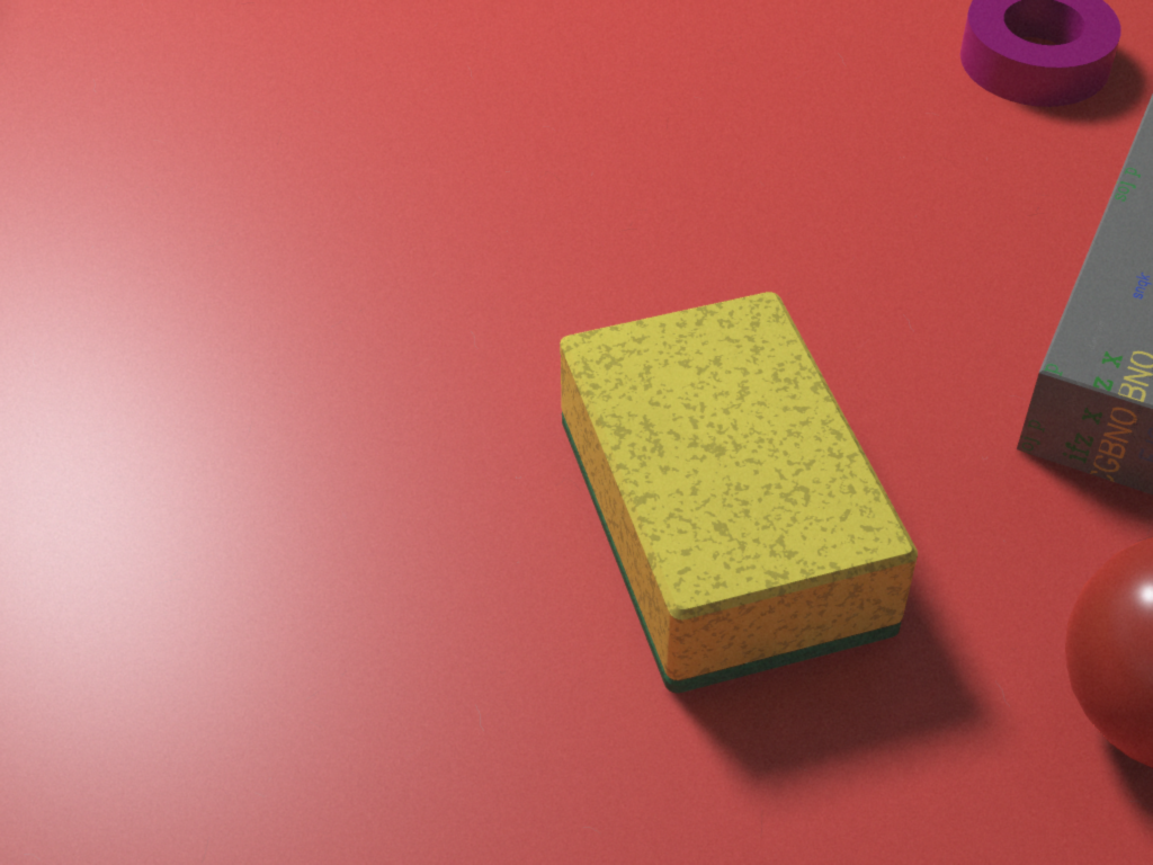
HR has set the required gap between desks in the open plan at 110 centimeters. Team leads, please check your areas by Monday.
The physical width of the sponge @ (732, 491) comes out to 8.1 centimeters.
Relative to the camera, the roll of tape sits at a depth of 65.4 centimeters.
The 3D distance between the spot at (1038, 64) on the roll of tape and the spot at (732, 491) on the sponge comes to 26.7 centimeters.
